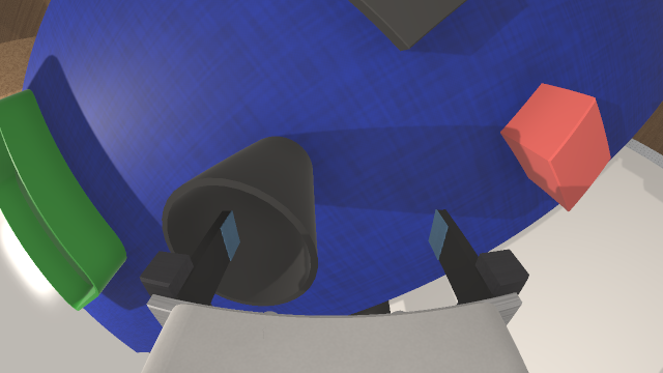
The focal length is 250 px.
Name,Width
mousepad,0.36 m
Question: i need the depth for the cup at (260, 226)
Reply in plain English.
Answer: I'd estimate 0.159 m.

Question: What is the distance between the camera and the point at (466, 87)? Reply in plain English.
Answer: About 0.143 m.

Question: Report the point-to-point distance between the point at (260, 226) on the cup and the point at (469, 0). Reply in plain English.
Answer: Roughly 0.209 m in a straight line.

